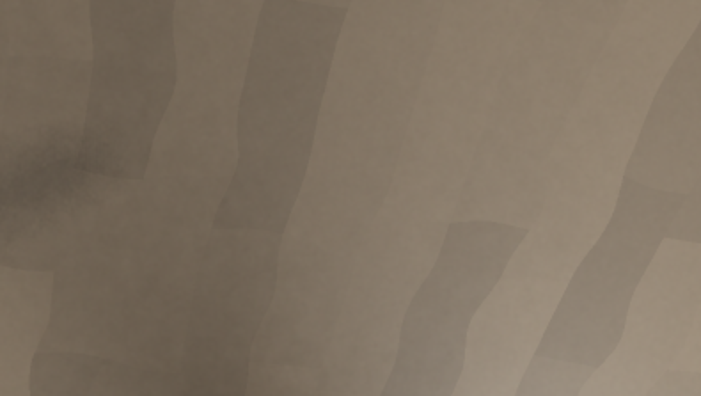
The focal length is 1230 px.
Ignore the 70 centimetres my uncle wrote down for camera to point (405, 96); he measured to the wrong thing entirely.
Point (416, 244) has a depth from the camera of 29 centimetres.
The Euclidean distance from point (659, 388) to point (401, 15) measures 13 centimetres.
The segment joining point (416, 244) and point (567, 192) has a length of 4 centimetres.
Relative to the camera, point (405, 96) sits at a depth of 26 centimetres.
